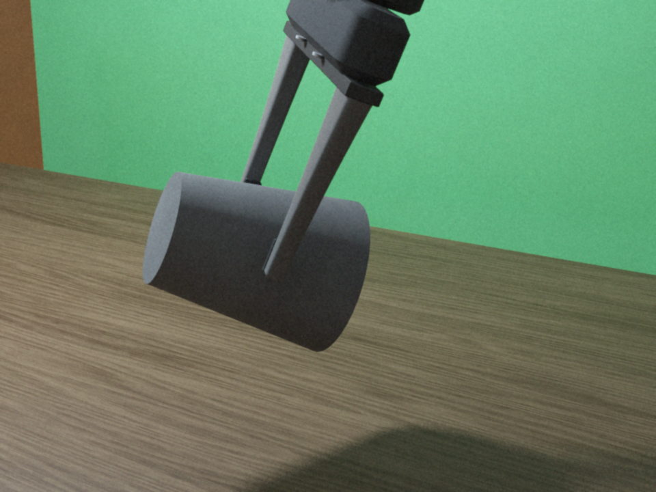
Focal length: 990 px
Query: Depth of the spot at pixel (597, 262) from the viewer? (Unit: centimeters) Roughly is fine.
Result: It's about 89 centimeters away.
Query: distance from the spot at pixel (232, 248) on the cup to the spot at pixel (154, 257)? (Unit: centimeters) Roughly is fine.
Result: Roughly 4 centimeters.
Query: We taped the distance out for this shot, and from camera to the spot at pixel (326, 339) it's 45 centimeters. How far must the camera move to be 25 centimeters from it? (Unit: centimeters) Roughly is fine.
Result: It works out to 20 centimeters.
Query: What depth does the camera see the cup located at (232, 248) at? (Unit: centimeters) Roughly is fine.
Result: That's 42 centimeters.
